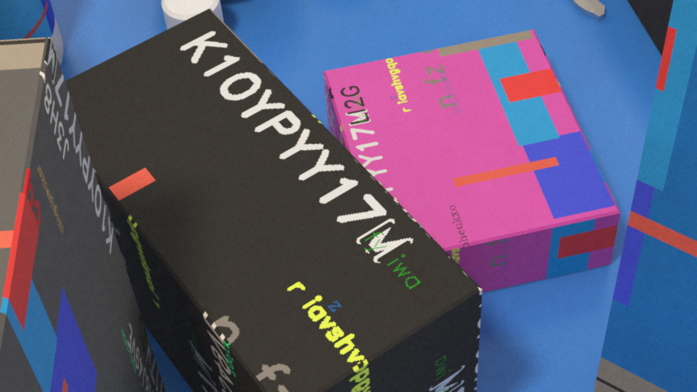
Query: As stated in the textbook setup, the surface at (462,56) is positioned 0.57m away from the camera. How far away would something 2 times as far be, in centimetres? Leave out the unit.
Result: 114
